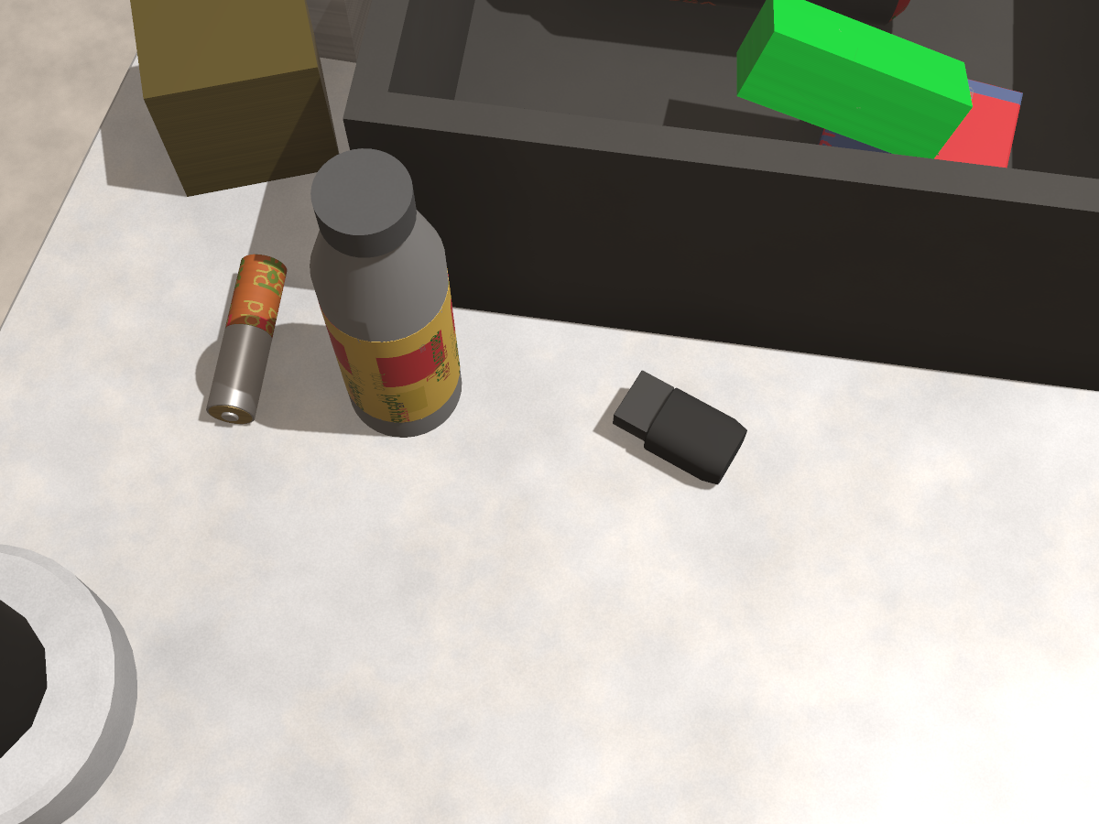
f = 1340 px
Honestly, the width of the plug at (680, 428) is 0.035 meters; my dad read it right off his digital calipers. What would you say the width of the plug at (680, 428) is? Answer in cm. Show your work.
Physical size = 3.5 cm (as stated)
So the width is 3.5 cm.
